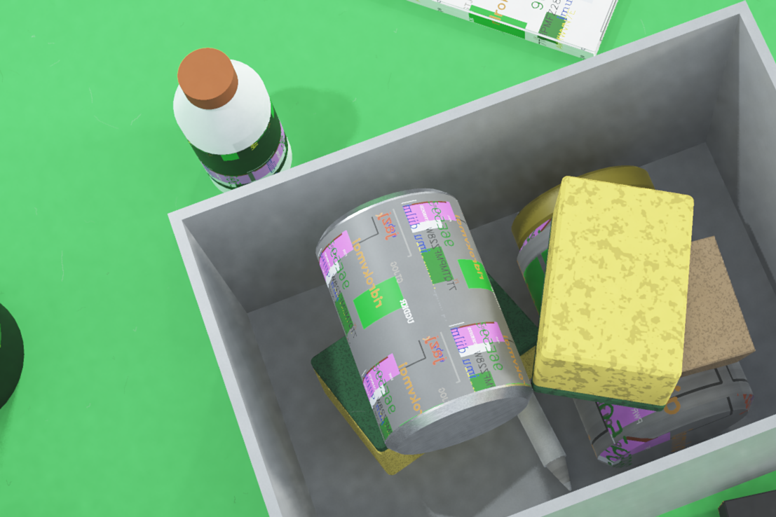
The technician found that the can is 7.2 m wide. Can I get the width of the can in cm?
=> It looks closer to 7.2 cm, so I'd double-check that 7.2 m.
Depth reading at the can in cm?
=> 69.4 cm
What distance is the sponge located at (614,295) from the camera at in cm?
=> 70.6 cm
